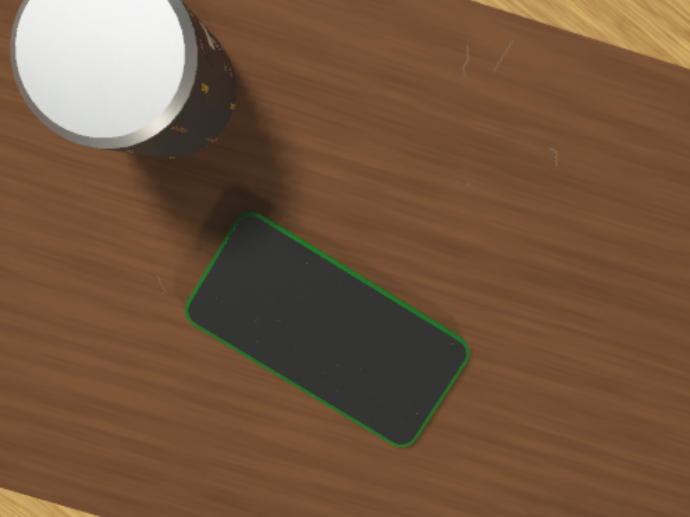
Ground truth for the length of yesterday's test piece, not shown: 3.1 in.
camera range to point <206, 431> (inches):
15.8
